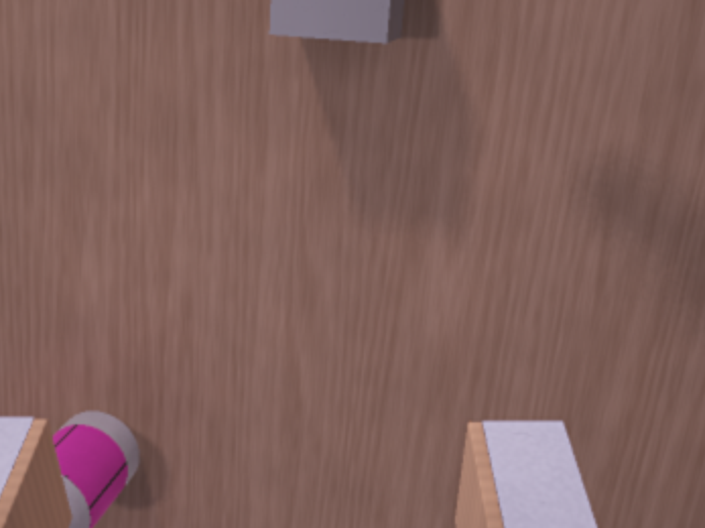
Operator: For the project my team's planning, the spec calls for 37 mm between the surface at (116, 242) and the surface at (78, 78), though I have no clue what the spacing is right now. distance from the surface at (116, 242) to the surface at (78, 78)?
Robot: 84 mm
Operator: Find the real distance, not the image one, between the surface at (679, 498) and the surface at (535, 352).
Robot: 101 mm
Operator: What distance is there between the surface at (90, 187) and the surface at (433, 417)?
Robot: 207 mm
